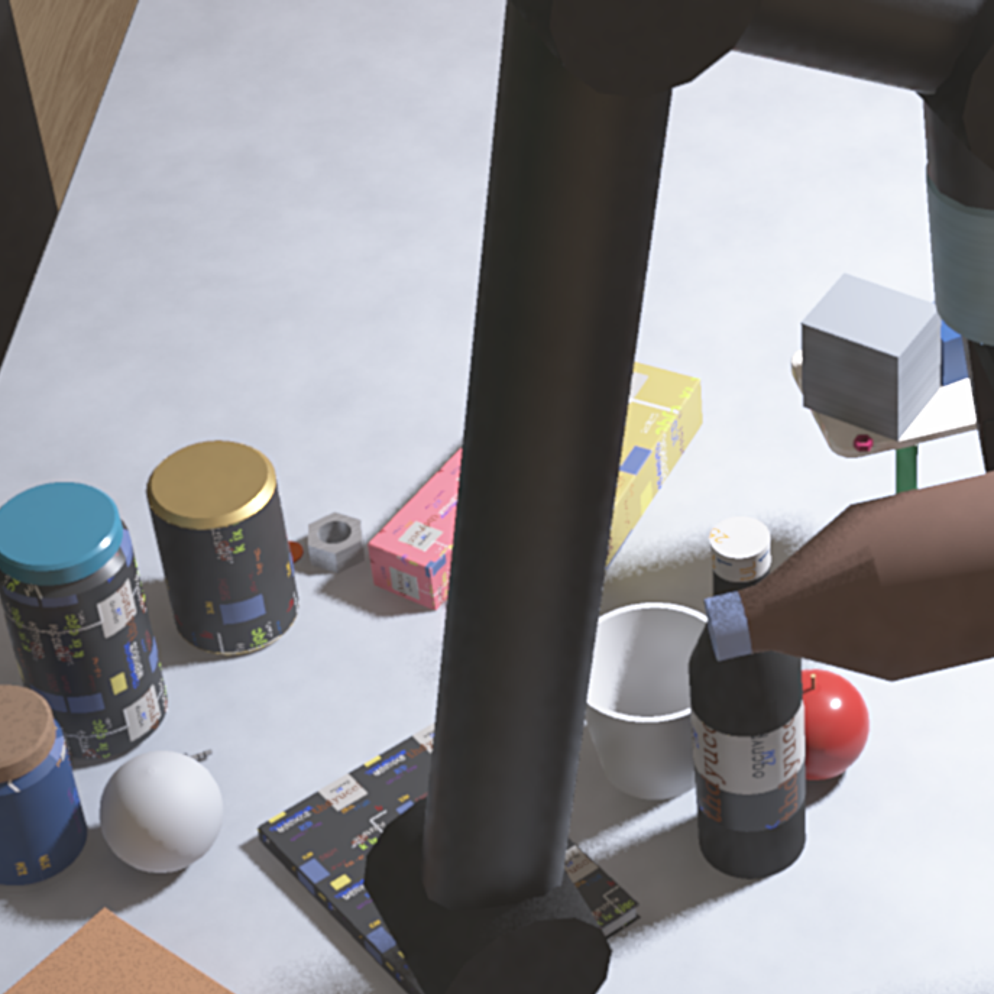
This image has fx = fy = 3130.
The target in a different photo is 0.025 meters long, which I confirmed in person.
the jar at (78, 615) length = 0.16 meters
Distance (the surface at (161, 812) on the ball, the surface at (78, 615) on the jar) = 0.12 meters
